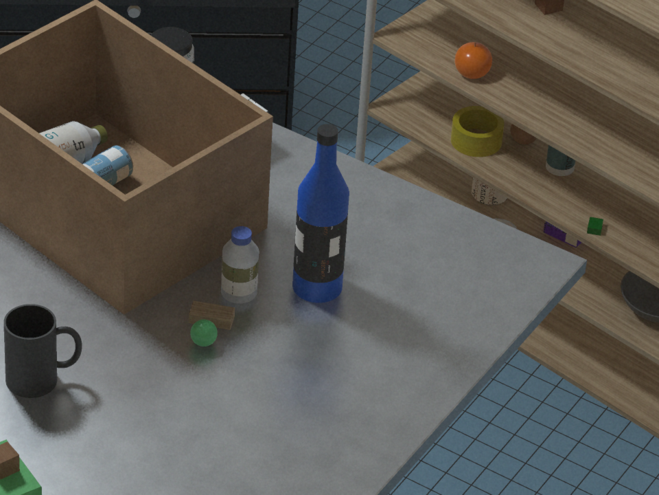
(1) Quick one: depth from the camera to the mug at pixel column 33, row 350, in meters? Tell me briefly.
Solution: Roughly 3.91 meters.
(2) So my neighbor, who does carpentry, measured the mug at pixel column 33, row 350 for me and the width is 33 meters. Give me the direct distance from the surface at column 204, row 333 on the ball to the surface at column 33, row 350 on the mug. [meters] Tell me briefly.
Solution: About 0.27 meters apart.
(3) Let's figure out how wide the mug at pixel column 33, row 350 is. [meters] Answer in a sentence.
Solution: It looks closer to 0.11 meters, so I'd double-check that 33 meters.
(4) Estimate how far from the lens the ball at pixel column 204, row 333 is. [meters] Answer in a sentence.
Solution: The ball at pixel column 204, row 333 sits about 4.04 meters away.
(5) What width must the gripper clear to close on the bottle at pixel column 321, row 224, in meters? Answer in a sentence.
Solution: I'd estimate 0.08 meters.
